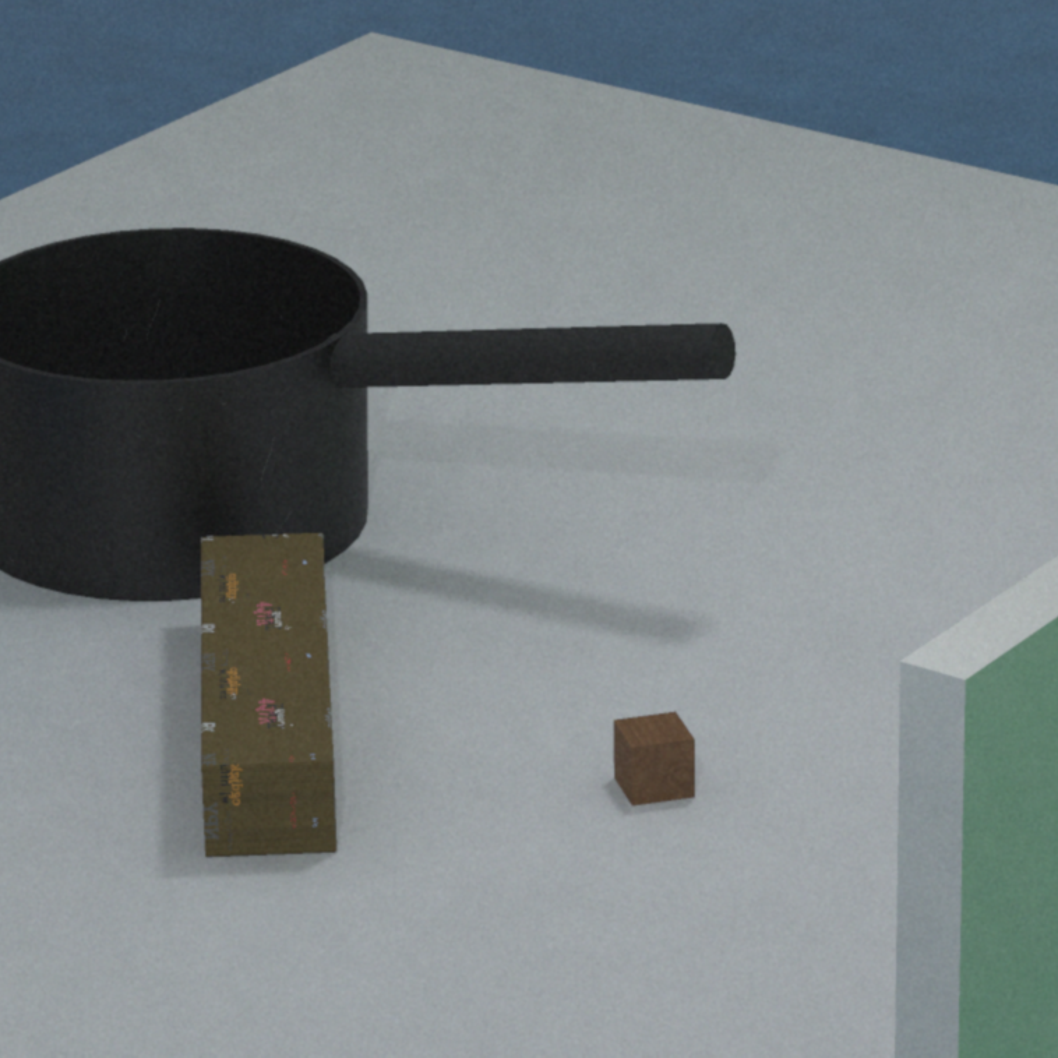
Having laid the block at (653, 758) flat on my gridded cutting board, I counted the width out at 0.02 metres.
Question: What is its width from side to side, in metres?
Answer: 0.02

